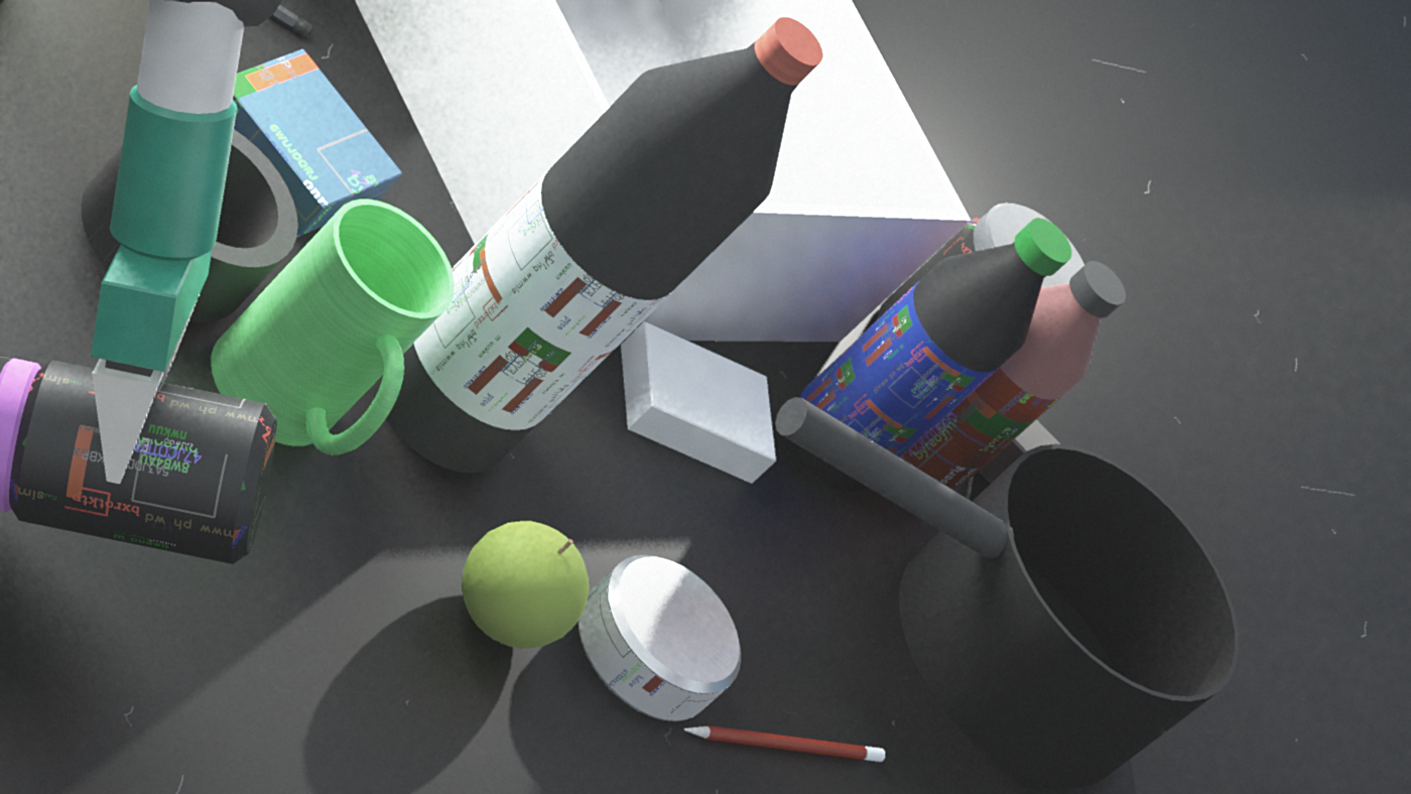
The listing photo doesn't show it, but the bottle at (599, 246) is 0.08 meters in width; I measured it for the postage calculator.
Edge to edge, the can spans 0.08 meters.
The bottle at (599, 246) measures 0.08 meters across.
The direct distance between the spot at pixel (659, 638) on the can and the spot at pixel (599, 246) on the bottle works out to 0.2 meters.
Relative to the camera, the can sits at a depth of 2.19 meters.
